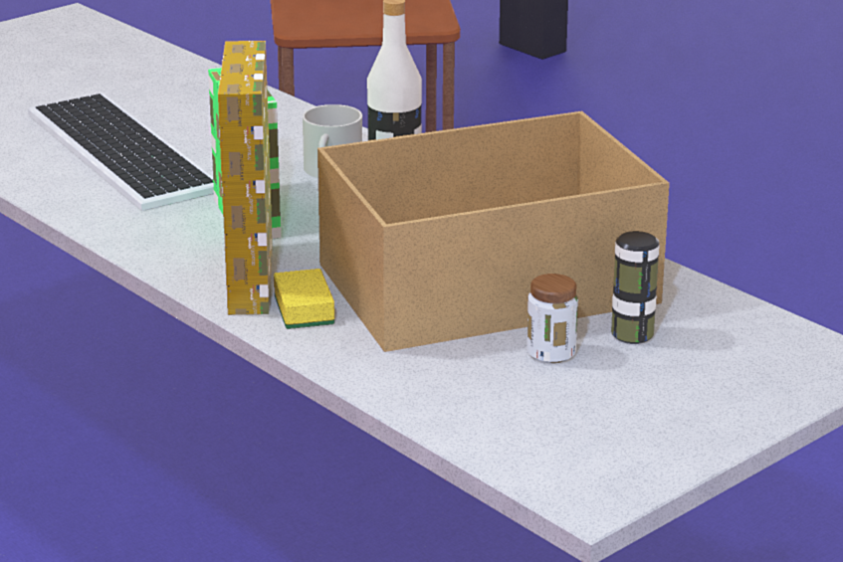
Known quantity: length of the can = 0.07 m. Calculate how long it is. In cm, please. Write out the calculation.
Physical size = 7.0 cm (as stated)
There's nothing to calculate: the length is 7.0 cm.
